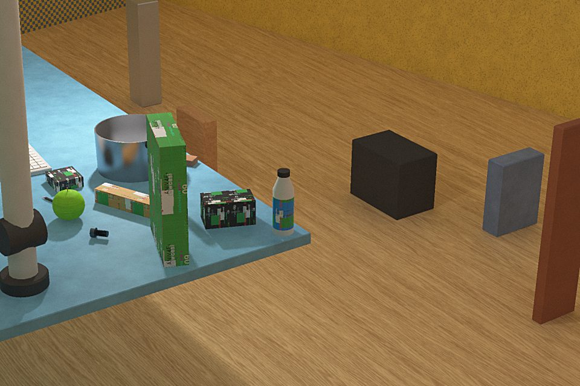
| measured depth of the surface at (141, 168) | 3.15 m |
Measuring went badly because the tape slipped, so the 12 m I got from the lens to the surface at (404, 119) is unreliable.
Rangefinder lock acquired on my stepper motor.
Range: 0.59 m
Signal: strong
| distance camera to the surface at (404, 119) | 5.71 m |
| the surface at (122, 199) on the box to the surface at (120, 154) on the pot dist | 0.18 m |
